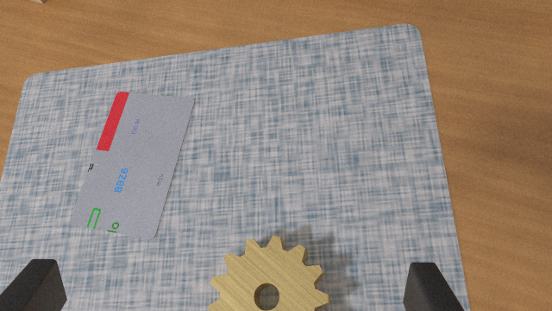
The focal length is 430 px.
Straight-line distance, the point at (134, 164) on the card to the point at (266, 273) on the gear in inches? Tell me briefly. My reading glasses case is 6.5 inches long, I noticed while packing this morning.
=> Approximately 4.1 inches.
